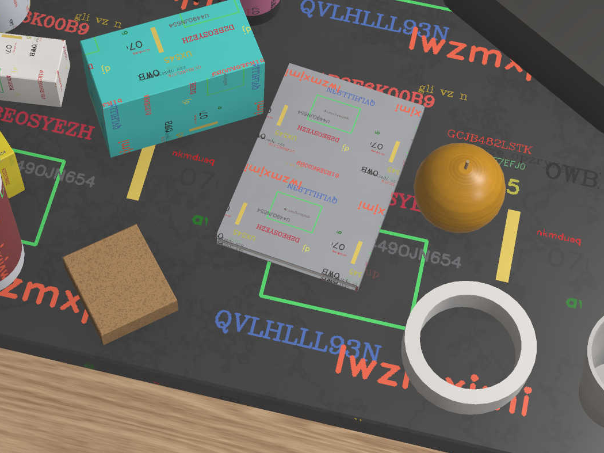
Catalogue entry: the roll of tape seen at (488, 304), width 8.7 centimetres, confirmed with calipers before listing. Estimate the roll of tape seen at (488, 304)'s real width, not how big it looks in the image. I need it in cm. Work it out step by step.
Physical size = 8.7 cm (from the question)
No estimate is needed, so the answer is 8.7 cm.
